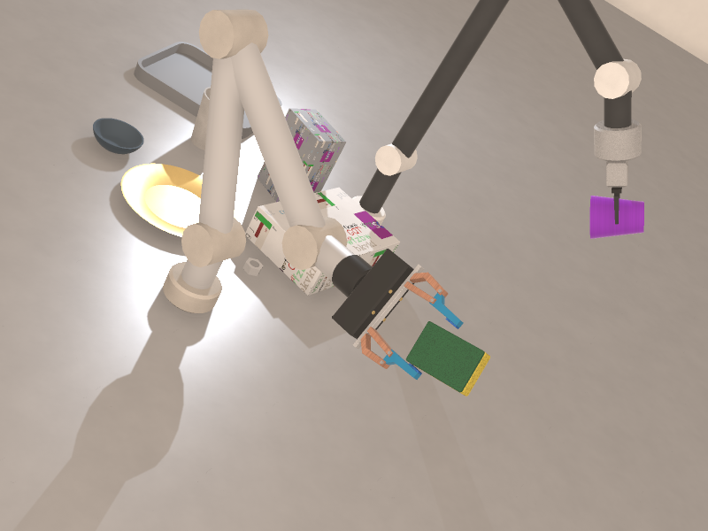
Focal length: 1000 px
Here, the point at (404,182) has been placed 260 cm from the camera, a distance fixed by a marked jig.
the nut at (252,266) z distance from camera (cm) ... 198.4
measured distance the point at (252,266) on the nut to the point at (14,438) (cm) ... 66.6
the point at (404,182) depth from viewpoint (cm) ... 260
